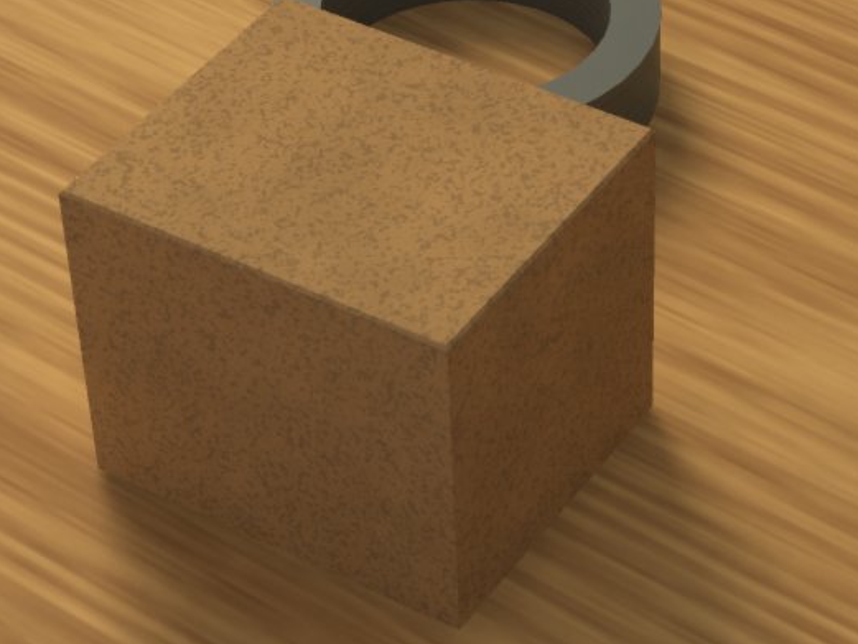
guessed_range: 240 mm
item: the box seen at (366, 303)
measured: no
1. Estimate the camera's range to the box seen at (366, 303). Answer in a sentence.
The range from the camera to the box seen at (366, 303) is 668 mm.
